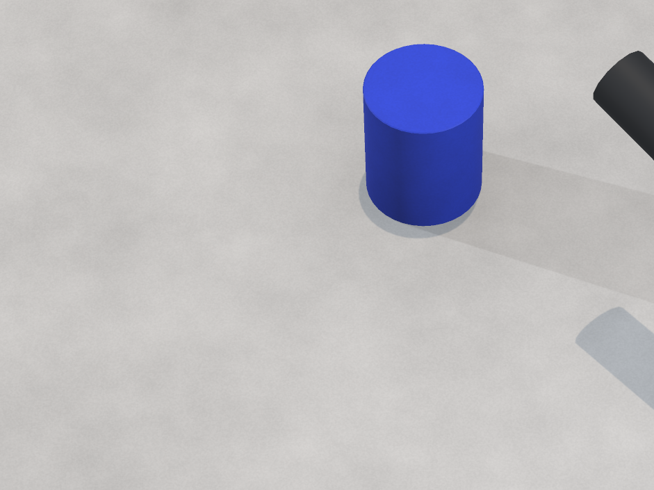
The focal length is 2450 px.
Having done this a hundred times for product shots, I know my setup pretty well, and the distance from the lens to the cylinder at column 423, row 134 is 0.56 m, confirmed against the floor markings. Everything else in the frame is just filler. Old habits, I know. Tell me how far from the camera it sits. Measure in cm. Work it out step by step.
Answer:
Depth = 56.0 cm (as stated)
There's nothing to calculate: the depth is 56.0 cm.
